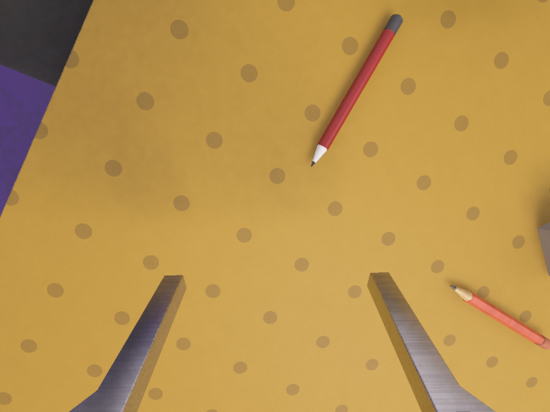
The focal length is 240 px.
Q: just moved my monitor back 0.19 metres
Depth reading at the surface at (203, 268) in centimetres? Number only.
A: 17.8
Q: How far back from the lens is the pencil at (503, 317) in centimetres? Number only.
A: 19.5
